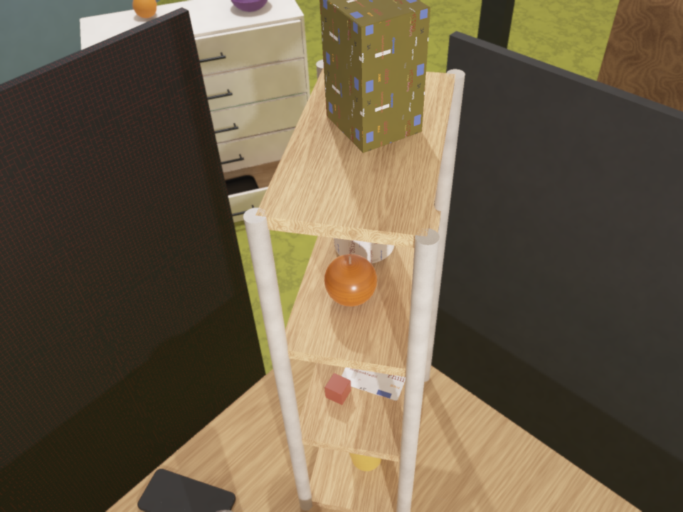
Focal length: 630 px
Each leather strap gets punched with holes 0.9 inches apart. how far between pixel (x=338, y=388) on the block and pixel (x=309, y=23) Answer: 127.4 inches
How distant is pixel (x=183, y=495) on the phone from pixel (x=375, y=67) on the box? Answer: 29.5 inches
